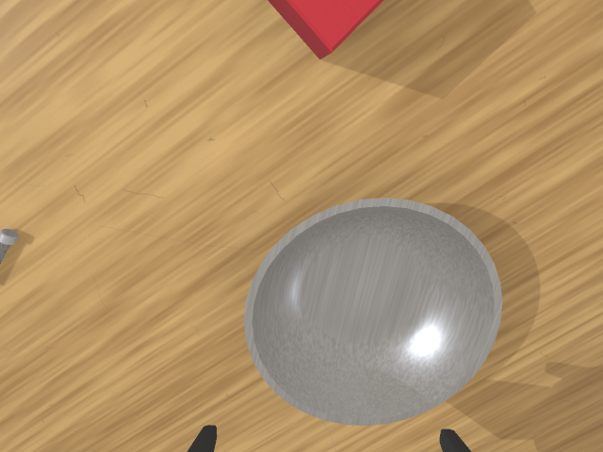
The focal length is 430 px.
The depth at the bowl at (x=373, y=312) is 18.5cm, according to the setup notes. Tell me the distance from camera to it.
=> 18.5cm
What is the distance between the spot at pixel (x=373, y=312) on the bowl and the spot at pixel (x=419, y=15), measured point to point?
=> 11.8cm
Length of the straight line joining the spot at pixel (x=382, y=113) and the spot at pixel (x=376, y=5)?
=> 5.3cm
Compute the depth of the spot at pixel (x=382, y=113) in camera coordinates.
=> 16.2cm
